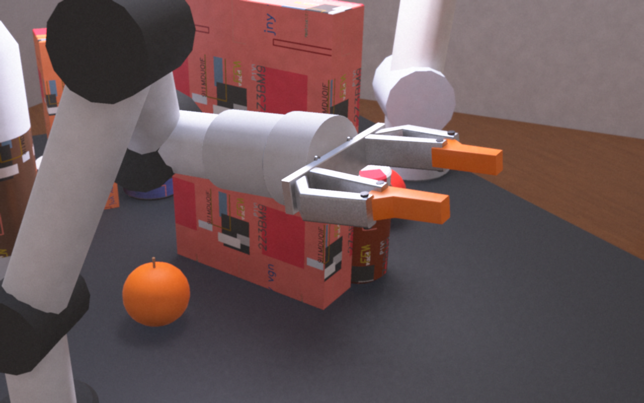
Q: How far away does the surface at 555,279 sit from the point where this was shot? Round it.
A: The depth is 78 centimeters.
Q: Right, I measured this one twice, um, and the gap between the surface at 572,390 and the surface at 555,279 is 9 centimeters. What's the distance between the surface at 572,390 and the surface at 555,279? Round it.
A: 9 centimeters
